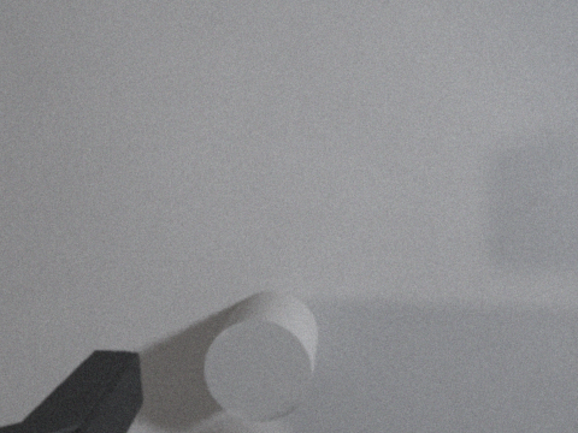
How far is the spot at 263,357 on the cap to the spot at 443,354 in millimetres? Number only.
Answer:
63
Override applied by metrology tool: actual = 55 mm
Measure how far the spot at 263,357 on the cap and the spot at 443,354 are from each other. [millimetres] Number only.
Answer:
55
